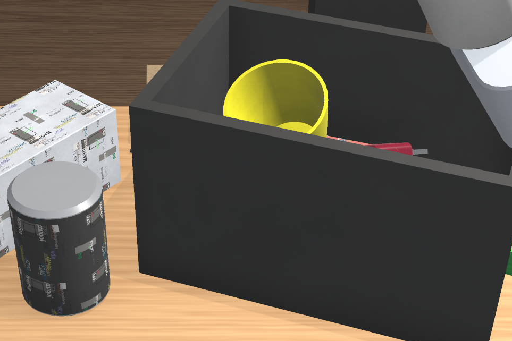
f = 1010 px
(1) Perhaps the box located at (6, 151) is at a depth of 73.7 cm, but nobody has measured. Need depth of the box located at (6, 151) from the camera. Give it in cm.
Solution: 87.5 cm.
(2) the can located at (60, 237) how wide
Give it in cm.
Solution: 7.1 cm.
